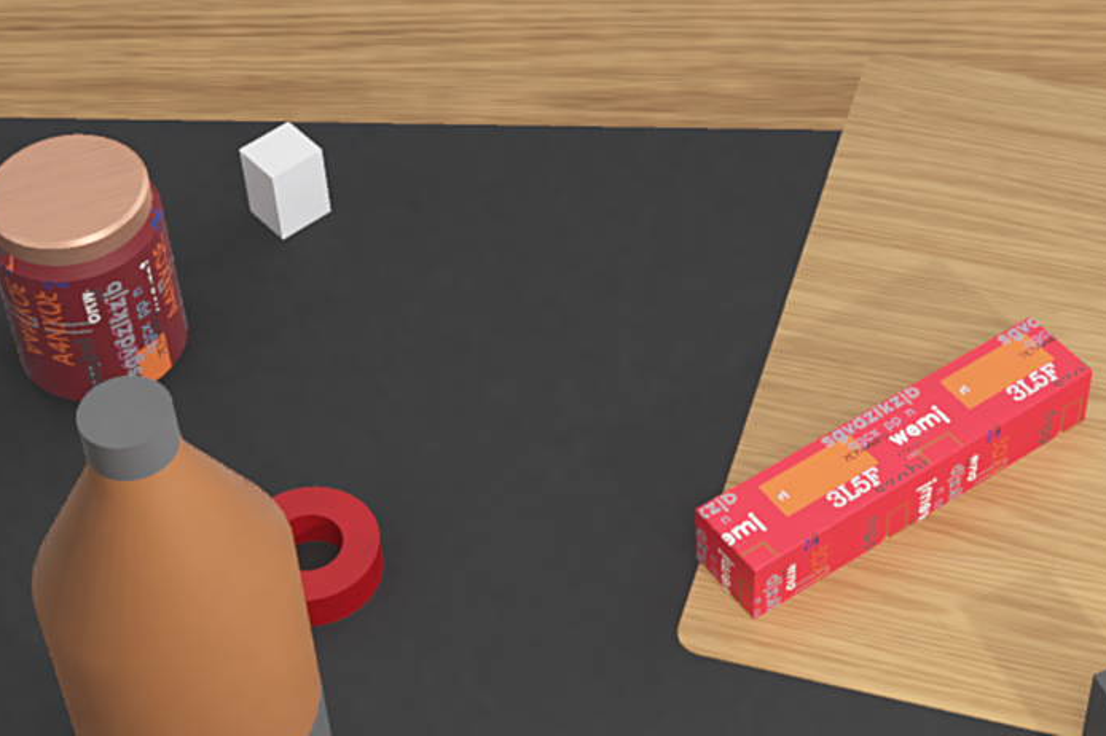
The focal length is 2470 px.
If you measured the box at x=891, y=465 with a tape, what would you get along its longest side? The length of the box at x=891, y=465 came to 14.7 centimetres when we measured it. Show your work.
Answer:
True size = 14.7 cm (from the question)
No estimate is needed, so the answer is 14.7 cm.
